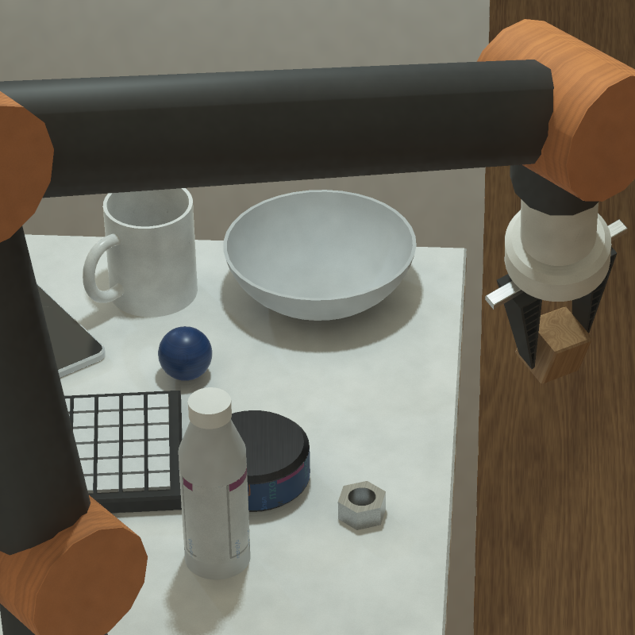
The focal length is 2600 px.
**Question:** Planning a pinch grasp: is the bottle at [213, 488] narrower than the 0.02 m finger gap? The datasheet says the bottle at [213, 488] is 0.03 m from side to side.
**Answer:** No.

